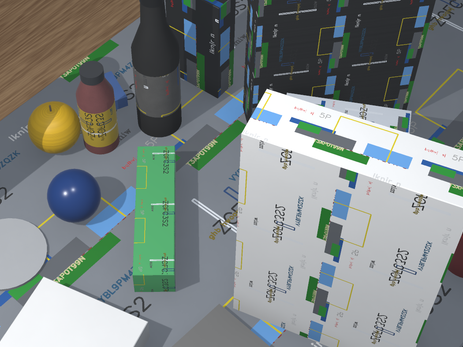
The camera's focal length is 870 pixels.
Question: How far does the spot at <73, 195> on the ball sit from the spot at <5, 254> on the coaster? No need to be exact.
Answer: 11 cm.

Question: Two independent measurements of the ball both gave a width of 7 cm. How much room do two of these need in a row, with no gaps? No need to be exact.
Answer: 14 cm.

